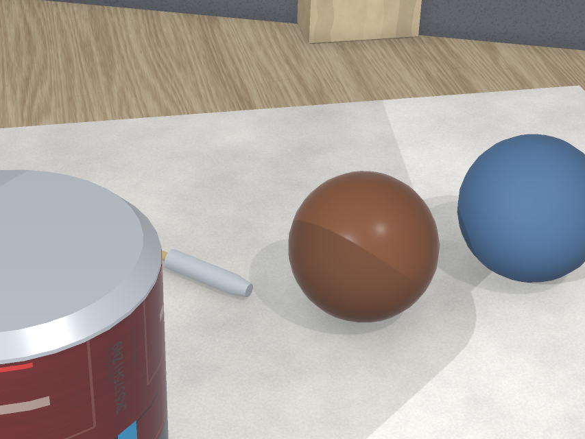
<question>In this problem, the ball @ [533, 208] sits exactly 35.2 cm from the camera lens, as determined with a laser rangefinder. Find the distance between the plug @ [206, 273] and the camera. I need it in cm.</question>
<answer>37.1 cm</answer>
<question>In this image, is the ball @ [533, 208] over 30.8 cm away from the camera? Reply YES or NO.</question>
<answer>YES</answer>
